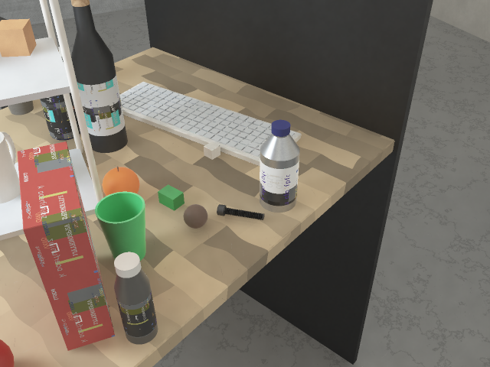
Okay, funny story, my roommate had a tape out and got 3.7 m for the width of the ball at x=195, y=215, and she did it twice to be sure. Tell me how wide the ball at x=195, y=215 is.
Roughly 3.7 centimeters. The 3.7 m figure must have the wrong number or unit.

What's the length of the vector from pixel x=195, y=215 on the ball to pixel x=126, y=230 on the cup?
~12.9 centimeters.

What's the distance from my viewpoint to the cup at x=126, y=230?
~73.6 centimeters.

